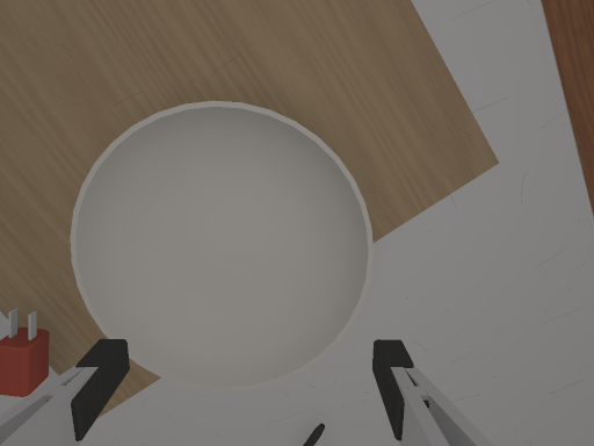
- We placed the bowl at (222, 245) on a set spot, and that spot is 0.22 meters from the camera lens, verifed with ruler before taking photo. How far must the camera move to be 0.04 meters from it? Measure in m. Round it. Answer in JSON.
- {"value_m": 0.18}
